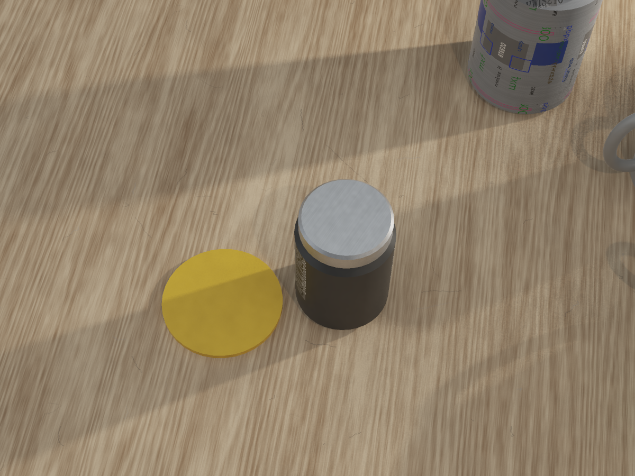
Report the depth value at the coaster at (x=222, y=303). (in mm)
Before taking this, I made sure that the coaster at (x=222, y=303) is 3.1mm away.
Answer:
That 3.1mm doesn't fit this picture. I'd estimate 761mm.
